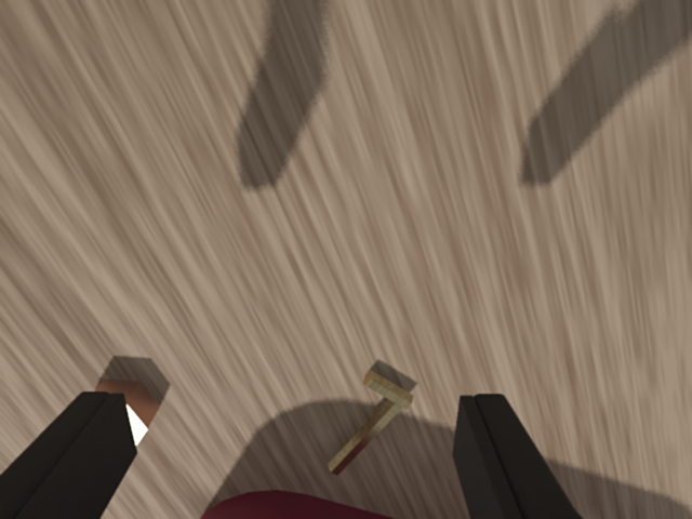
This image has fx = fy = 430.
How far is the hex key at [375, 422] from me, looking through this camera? about 13.9 centimetres
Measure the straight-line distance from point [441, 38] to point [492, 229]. about 5.1 centimetres
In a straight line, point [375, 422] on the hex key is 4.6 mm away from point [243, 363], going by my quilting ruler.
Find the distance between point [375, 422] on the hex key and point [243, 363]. 4.6 mm can't be right. It looks like about 4.6 centimetres.
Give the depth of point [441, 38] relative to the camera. about 10.1 centimetres
